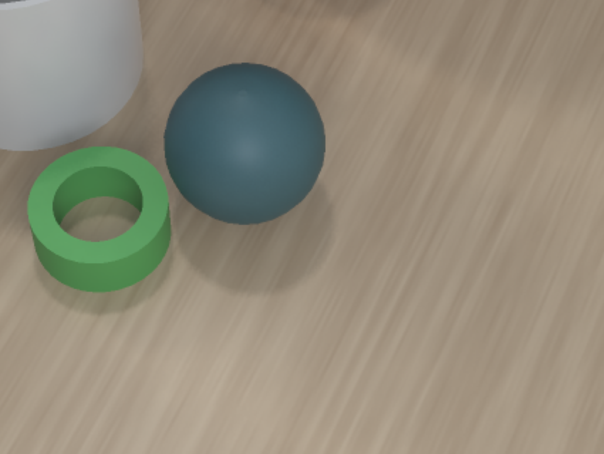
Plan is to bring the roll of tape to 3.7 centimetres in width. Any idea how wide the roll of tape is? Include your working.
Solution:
Distance ≈ 58.5 cm
Opposite edges: (32, 230), (168, 208)
Apparent size = √((168 − 32)² + (230 − 208)²) = 138 px
Focal length ≈ 1680 px
Actual size = distance × apparent size / focal length = 58.5 × 138 / 1680 = 4.8 cm
